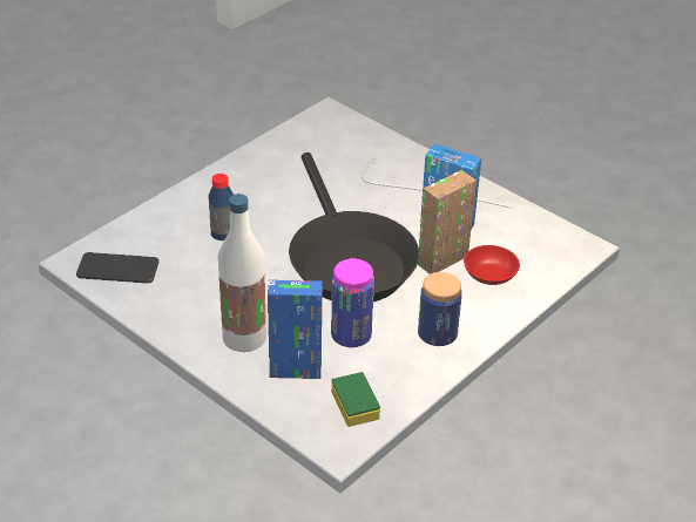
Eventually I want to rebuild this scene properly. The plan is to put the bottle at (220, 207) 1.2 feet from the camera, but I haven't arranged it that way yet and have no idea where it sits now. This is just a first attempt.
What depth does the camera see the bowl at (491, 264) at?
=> about 7.7 feet
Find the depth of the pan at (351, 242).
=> about 7.8 feet
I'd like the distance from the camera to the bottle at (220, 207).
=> about 7.7 feet
